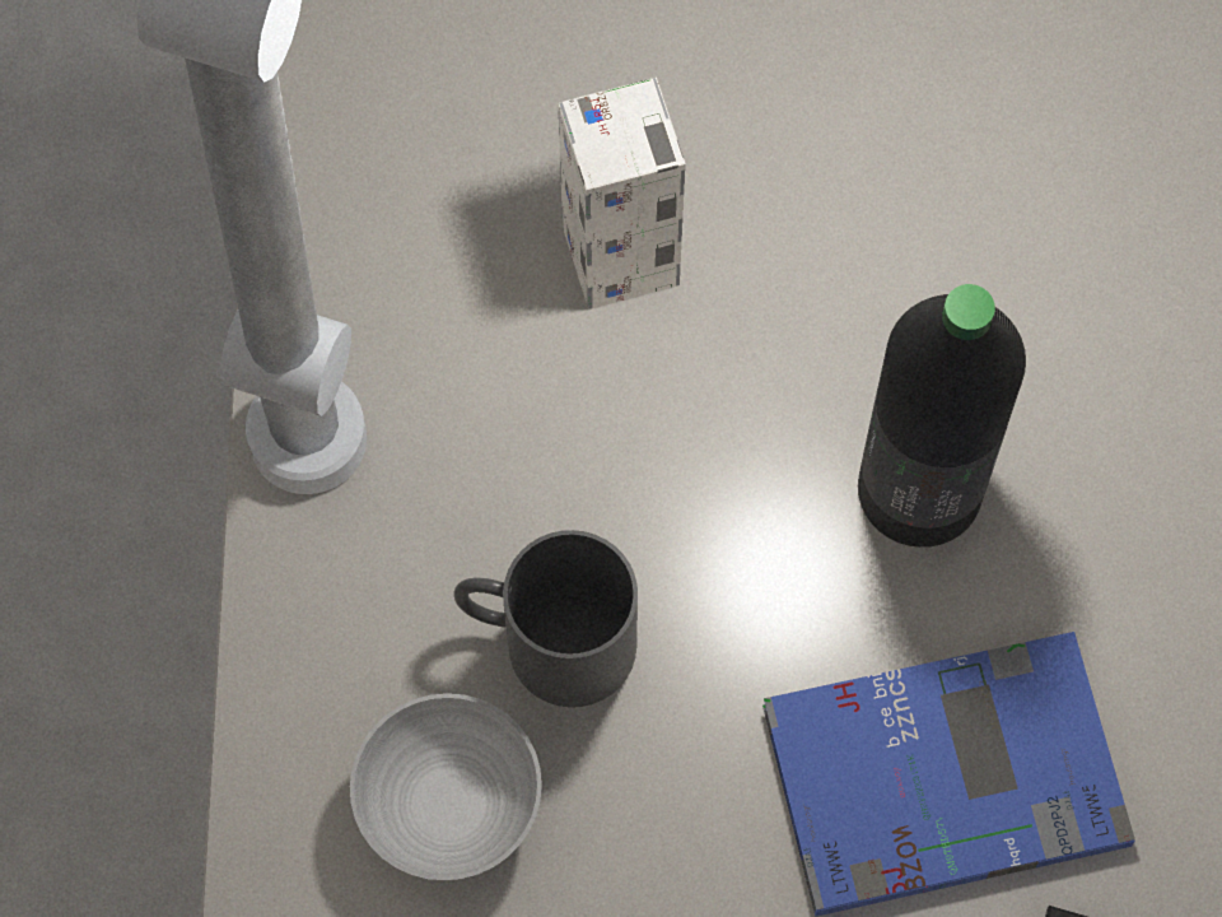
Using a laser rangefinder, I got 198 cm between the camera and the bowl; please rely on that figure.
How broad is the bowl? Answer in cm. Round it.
12 cm

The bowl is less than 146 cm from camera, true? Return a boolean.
false

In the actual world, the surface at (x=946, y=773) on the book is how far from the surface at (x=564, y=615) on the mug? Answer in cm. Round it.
28 cm

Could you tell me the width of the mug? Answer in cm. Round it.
10 cm

